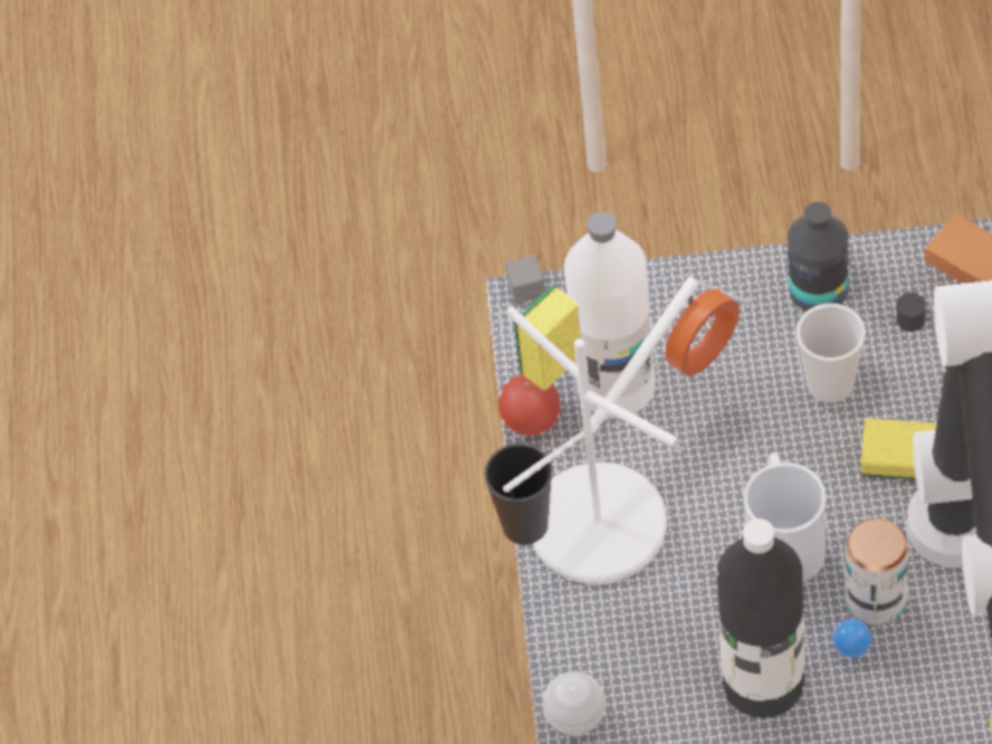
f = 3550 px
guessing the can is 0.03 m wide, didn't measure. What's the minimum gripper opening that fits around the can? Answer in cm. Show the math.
Distance from the camera ~ 375.6 cm
Edges: (847, 570), (906, 572)
Apparent size = sqrt((906 - 847)**2 + (572 - 570)**2) = 59 px
Real size = distance from the camera * apparent size / focal length = 375.6 * 59 / 3550 = 6.2 cm
